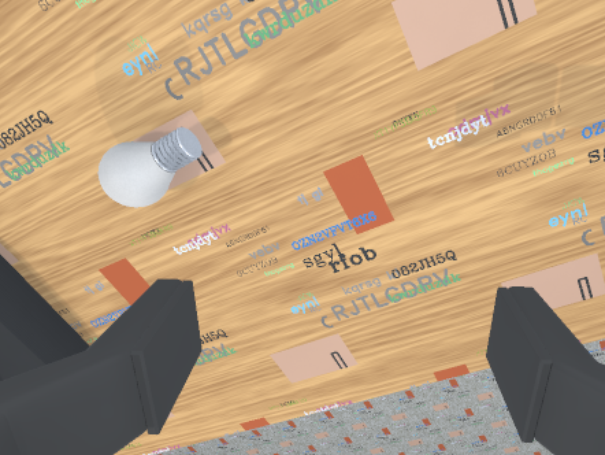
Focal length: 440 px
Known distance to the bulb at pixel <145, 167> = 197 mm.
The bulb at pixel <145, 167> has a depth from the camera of 197 mm.
